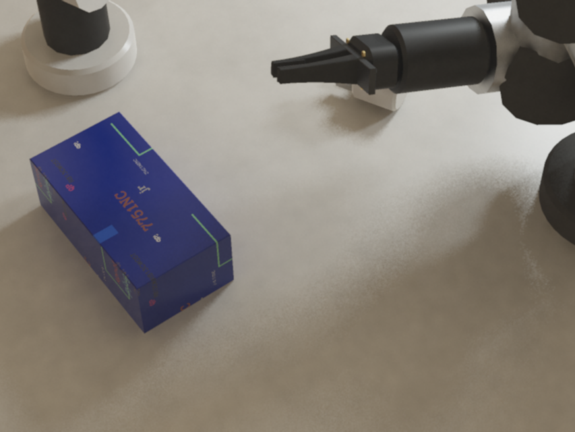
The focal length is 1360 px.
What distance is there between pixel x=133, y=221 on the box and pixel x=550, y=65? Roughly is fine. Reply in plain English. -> About 37 cm apart.
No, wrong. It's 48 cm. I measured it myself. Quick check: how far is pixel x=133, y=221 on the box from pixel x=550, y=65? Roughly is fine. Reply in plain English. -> The answer is 48 cm.
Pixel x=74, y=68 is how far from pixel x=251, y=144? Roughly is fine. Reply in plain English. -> 24 cm
